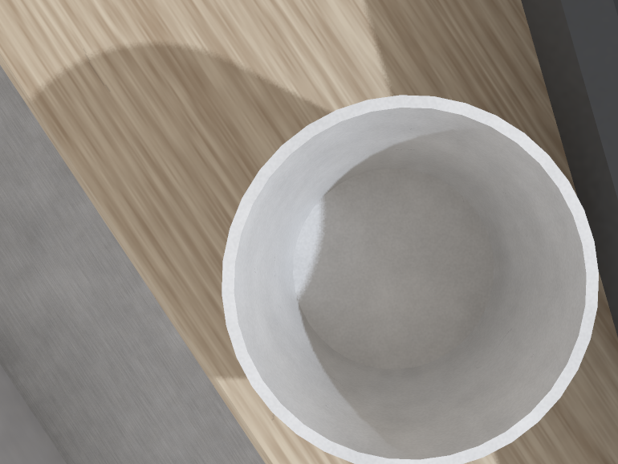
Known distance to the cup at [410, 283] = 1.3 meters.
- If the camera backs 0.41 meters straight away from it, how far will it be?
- 1.71 meters
